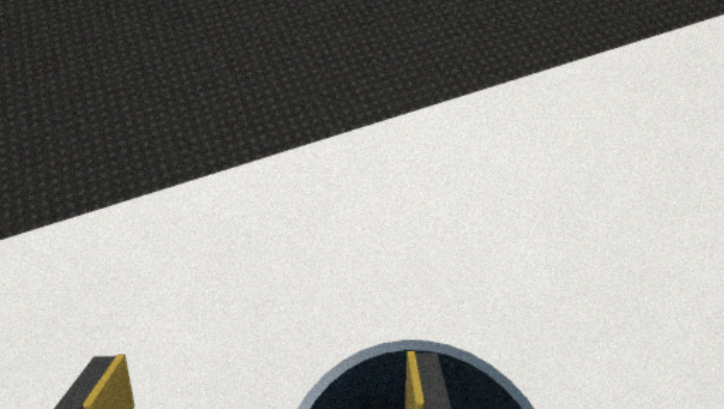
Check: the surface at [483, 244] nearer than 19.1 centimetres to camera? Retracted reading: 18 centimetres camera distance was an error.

nope

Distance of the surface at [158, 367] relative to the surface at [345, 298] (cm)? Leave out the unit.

9.2

